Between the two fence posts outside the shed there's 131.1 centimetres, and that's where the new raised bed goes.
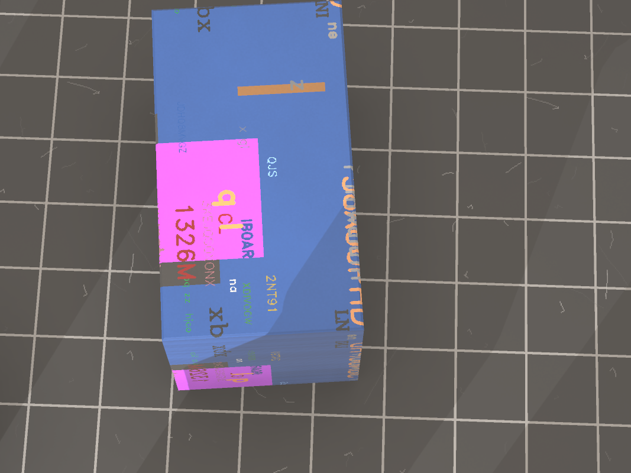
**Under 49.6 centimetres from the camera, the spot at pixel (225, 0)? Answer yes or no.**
No

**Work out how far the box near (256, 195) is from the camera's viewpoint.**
54.6 centimetres

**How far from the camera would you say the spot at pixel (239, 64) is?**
56 centimetres

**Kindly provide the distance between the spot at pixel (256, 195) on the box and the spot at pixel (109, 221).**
9.3 centimetres

